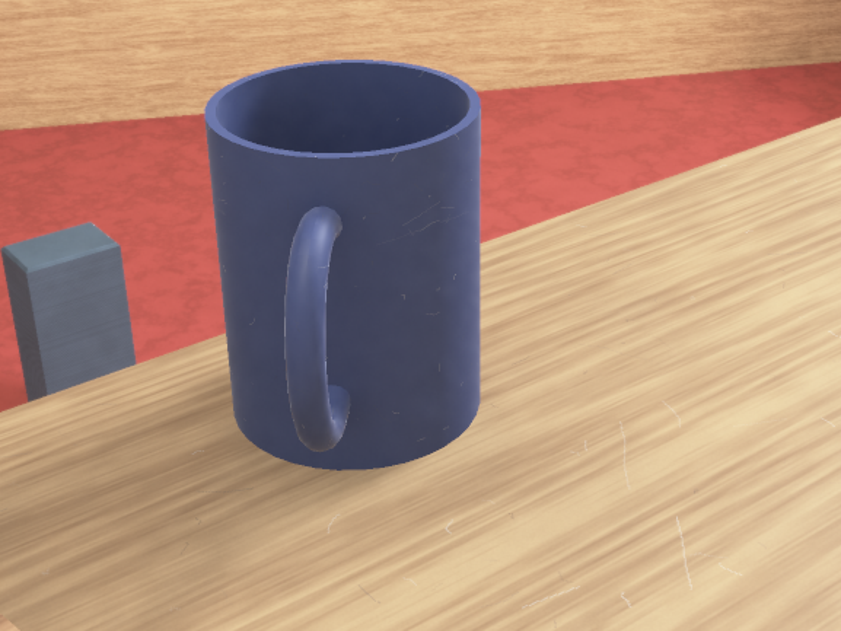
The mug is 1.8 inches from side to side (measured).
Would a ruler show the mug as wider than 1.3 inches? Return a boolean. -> true
